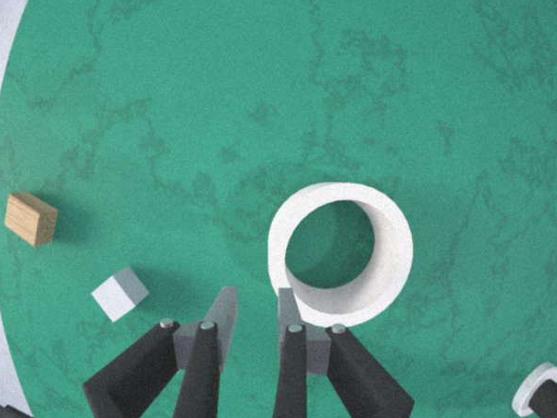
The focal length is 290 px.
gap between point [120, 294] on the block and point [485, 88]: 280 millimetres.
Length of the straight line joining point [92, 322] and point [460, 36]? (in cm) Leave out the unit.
34
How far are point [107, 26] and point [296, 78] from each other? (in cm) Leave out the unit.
13.9
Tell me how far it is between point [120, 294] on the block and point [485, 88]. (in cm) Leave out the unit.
28
